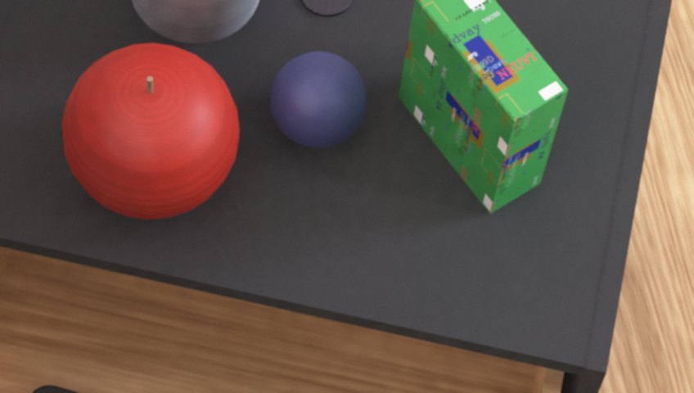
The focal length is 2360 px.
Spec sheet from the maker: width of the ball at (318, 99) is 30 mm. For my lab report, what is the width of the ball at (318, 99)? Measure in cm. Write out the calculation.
Real size = 3.0 cm (from the question)
There's nothing to calculate: the width is 3.0 cm.
